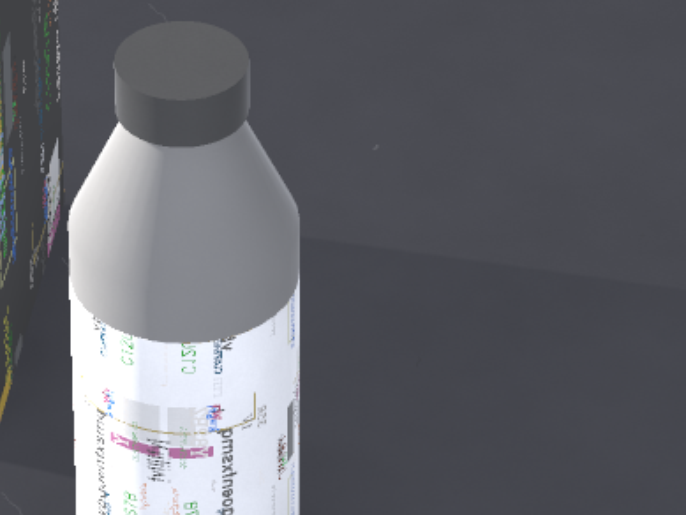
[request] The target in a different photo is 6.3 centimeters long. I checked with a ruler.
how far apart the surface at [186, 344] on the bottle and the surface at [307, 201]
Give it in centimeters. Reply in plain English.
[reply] Straight-line distance, the surface at [186, 344] on the bottle to the surface at [307, 201]: 19.1 centimeters.
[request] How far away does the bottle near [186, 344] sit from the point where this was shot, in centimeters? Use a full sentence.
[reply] The bottle near [186, 344] is at a depth of 117 centimeters.
